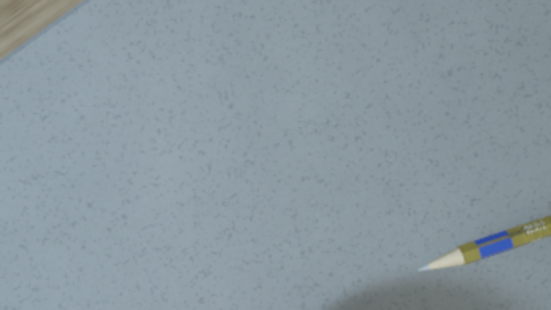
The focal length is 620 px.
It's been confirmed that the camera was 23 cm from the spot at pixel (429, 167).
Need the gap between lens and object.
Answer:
It's 23 cm away.
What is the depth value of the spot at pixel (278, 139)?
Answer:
It's 22.8 cm away.
